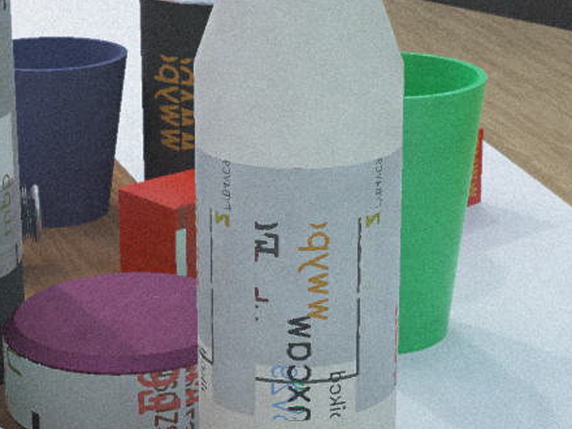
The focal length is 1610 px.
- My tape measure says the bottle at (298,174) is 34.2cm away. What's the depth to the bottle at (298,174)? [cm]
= 34.2
